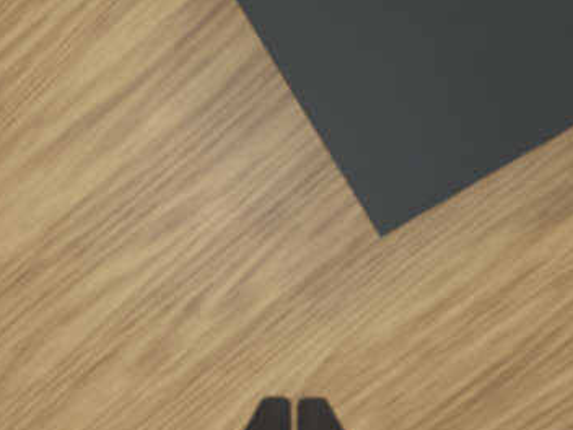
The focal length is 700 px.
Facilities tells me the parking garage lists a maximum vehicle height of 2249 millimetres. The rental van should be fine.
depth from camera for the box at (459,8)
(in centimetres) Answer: about 32.4 cm
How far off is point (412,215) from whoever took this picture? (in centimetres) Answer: about 35.2 cm
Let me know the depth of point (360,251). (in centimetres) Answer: about 46.2 cm
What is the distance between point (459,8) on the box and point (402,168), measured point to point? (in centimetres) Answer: about 7.7 cm
